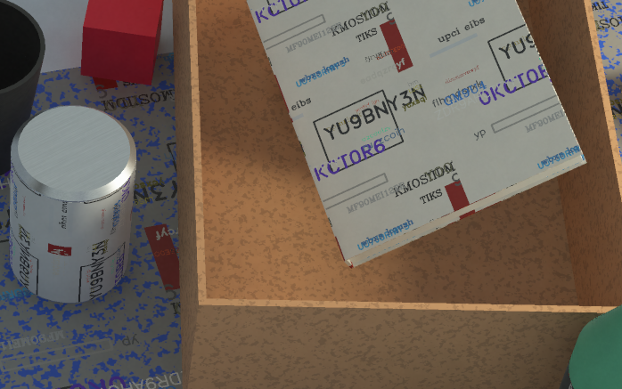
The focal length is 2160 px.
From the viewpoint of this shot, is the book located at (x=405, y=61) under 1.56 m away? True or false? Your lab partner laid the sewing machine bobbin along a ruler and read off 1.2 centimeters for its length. true
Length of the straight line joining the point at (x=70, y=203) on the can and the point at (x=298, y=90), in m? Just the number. 0.16
